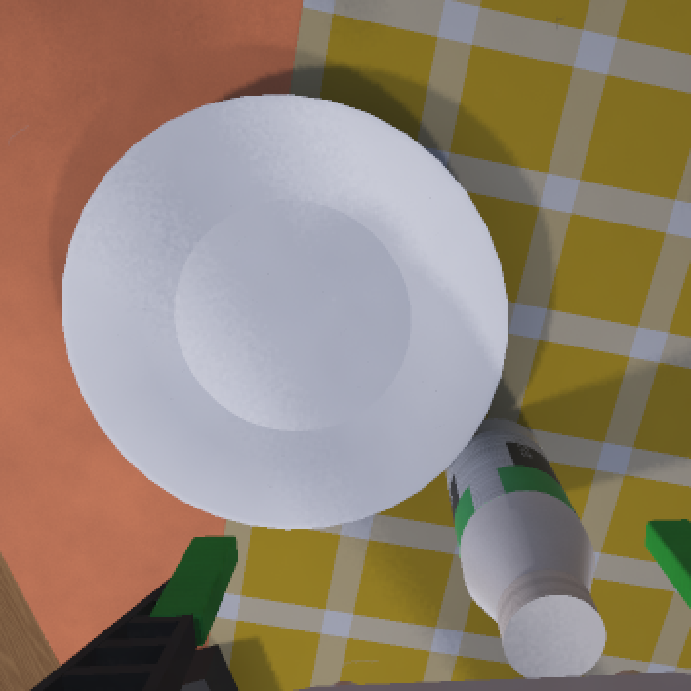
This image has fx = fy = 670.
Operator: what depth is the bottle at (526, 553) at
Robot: 8.1 in
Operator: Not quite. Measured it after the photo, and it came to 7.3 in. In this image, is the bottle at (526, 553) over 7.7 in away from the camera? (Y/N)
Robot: N
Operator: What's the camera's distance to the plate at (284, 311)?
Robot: 10.4 in
